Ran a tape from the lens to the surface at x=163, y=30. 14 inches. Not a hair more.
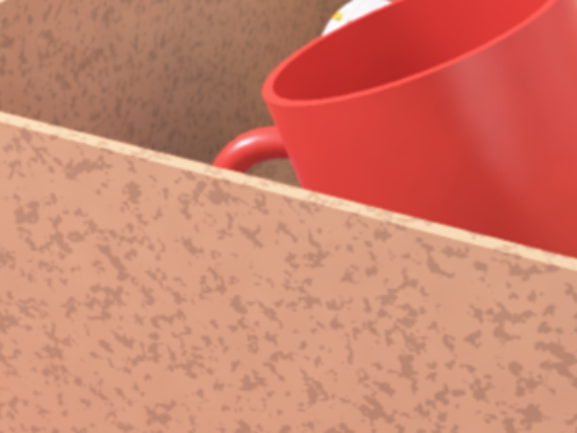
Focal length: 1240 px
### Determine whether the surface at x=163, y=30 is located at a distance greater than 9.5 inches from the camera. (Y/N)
Y

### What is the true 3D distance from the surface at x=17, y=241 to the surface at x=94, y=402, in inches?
1.5 inches

